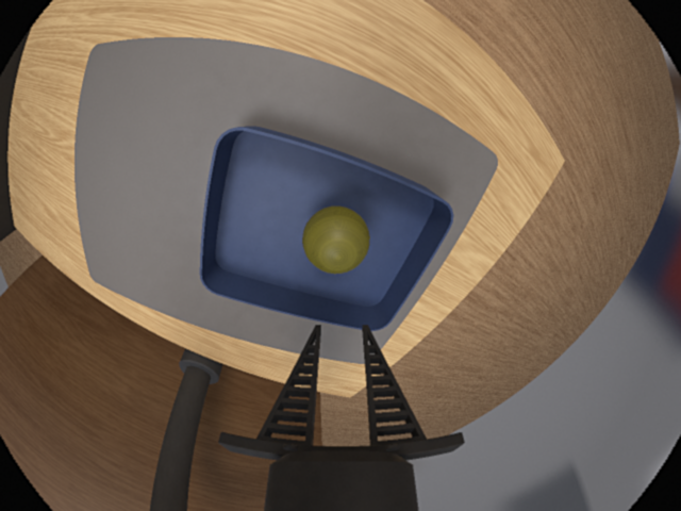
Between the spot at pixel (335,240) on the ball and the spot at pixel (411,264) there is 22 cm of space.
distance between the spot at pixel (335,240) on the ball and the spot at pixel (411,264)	22 cm
